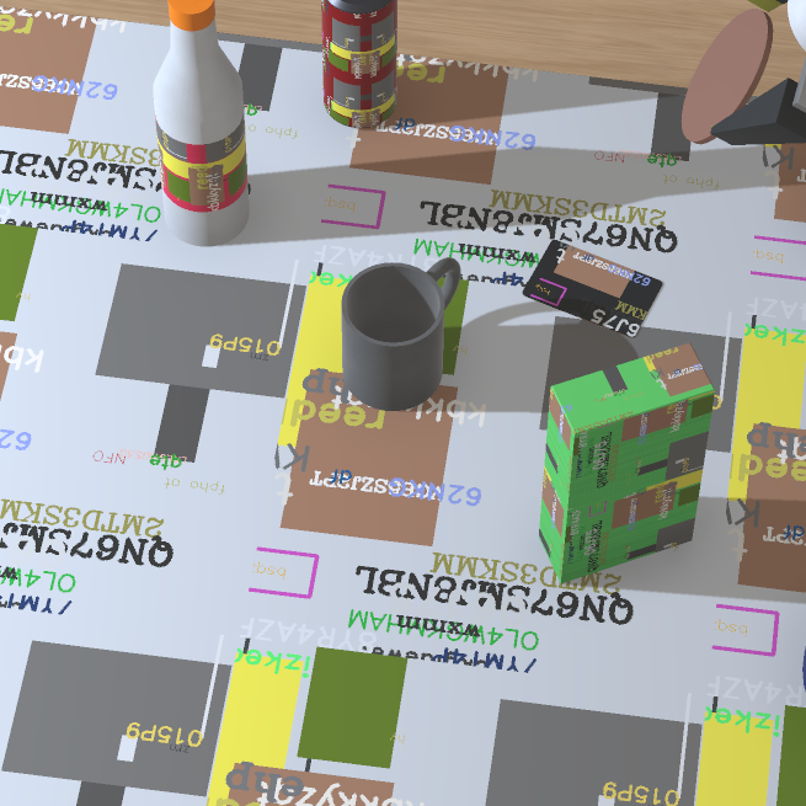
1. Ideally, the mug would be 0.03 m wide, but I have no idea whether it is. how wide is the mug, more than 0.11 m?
No.
